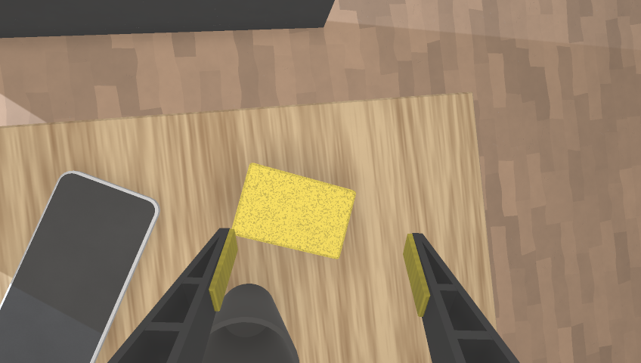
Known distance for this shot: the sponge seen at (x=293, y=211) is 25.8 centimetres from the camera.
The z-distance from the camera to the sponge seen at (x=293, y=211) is 25.8 centimetres.
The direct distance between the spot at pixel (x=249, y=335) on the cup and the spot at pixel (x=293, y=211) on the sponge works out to 11.4 centimetres.
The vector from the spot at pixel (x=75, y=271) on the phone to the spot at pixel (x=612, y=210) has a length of 141.7 centimetres.
